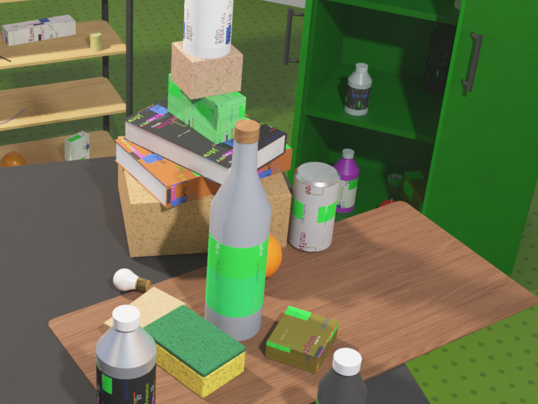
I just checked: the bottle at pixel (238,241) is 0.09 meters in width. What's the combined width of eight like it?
0.72 meters

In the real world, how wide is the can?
0.08 meters

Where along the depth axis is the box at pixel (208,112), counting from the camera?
1.75 meters

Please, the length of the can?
0.16 meters

